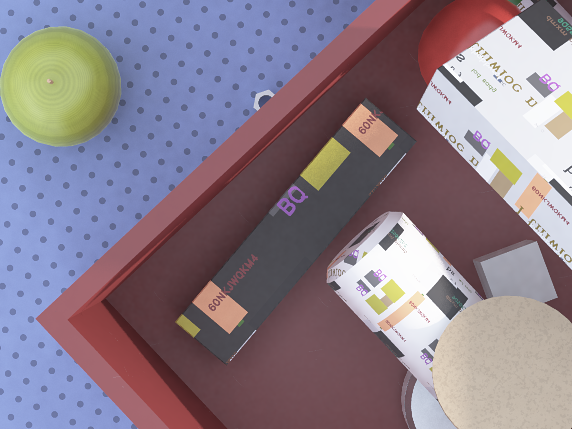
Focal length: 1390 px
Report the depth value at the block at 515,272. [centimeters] 91
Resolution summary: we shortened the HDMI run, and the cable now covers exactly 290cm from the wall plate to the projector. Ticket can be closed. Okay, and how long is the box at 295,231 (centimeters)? 19.4
